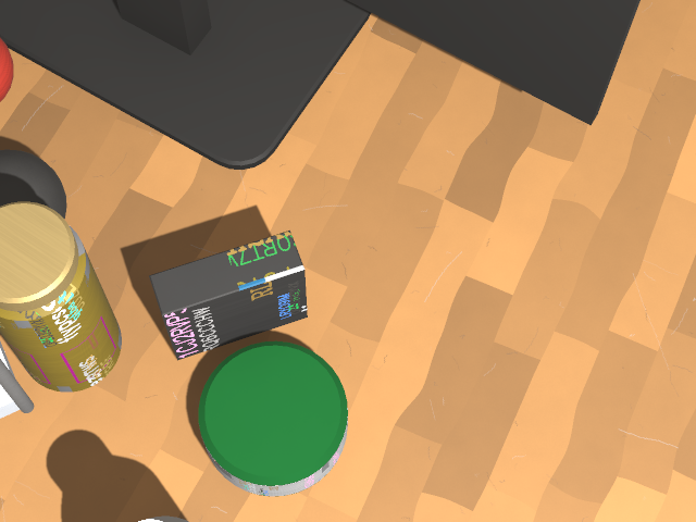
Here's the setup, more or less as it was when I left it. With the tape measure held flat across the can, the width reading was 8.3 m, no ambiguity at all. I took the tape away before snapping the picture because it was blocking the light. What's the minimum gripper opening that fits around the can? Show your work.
8.3 m can't be right, so I'll go by the picture.
Depth ≈ 73.5 cm
Endpoints: (199, 419), (347, 419)
Size in pixels = 347 - 199 = 148 px
Focal length ≈ 1300 px
True size = depth × size in pixels / focal length = 73.5 × 148 / 1300 = 8.4 cm
